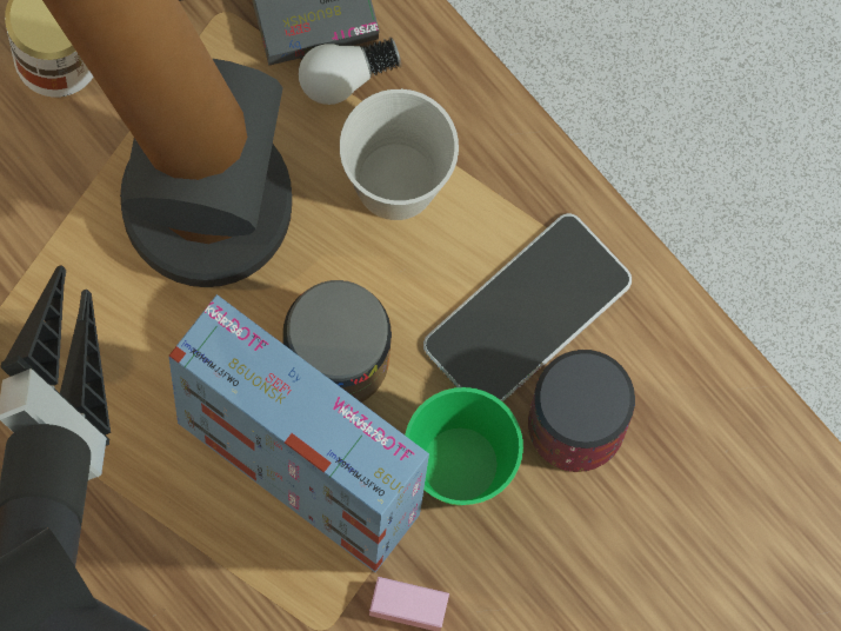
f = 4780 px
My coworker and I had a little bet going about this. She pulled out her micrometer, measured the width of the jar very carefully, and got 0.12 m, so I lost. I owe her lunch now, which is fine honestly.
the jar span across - 0.12 m.
